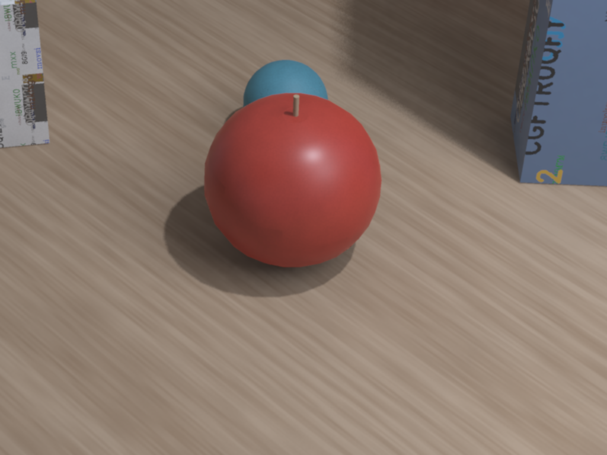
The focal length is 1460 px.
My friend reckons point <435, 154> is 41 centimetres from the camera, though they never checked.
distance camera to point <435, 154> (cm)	74.4
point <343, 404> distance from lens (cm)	61.5
